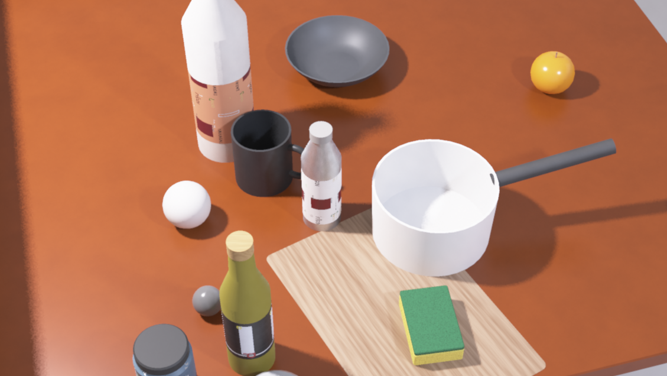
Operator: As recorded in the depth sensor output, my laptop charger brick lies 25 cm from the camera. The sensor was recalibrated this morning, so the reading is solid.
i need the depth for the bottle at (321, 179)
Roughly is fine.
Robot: Somewhere near 136 cm.
